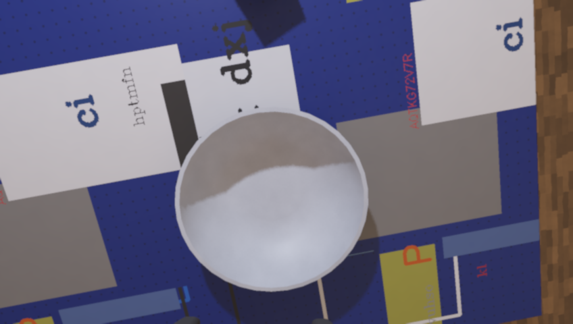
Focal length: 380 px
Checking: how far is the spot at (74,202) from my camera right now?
11.7 in.

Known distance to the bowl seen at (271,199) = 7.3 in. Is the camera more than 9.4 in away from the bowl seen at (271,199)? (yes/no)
No.

